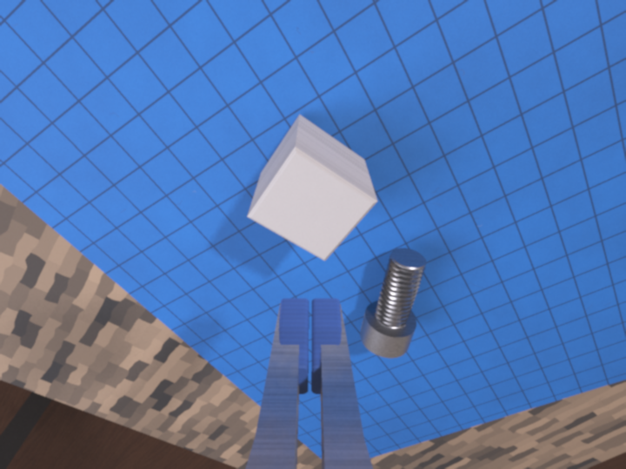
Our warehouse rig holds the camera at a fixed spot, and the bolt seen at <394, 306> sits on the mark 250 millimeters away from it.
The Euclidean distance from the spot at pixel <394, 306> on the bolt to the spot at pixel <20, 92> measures 256 millimeters.
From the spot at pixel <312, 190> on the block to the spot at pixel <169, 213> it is 120 millimeters.
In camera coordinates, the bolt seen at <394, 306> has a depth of 250 millimeters.
